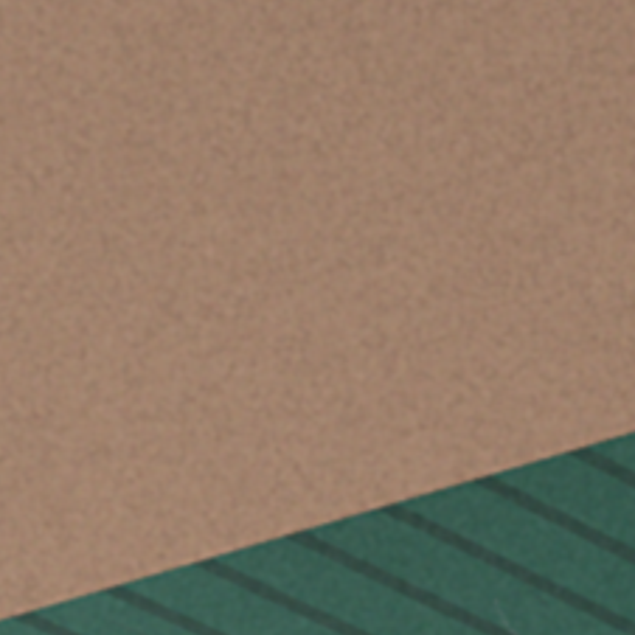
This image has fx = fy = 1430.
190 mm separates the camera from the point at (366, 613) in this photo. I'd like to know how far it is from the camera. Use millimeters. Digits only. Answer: 190
